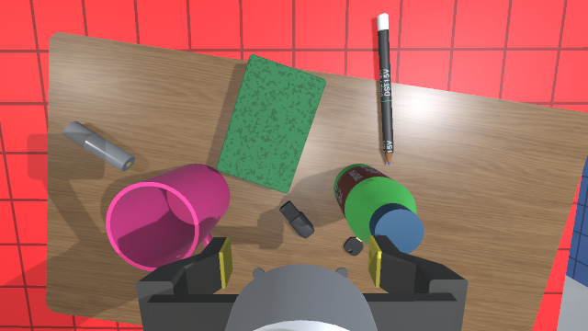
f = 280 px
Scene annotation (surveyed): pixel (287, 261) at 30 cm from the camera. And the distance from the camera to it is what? 30 cm
